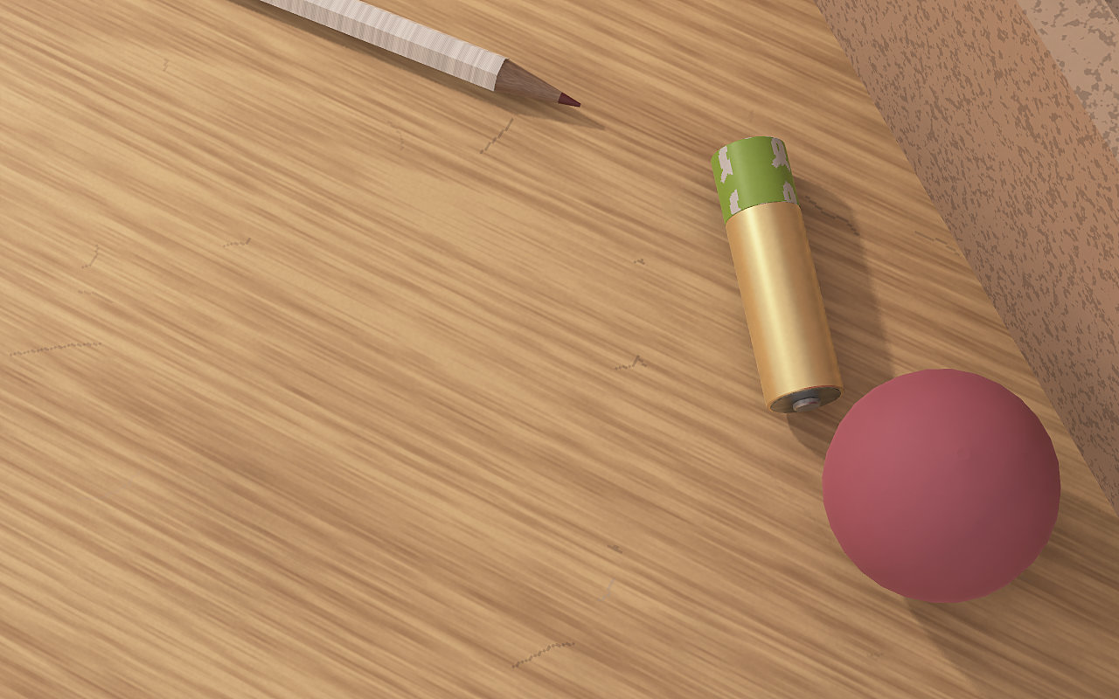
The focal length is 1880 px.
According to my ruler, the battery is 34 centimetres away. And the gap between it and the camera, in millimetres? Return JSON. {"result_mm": 340}
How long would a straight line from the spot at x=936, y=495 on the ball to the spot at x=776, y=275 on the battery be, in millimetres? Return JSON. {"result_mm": 57}
